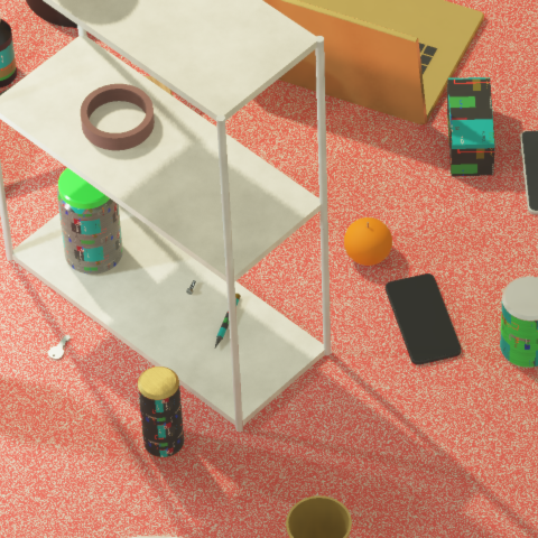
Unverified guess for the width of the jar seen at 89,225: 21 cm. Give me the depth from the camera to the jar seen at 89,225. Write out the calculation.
True size: about 7.9 cm
Edge pixels: (60, 223), (119, 216)
Size in the image = sqrt((119 - 60)^2 + (223 - 216)^2) = 59 px
Focal length: about 3290 px
Depth = focal length * true size / size in the image = 3290 * 7.9 / 59 = 440.5 cm
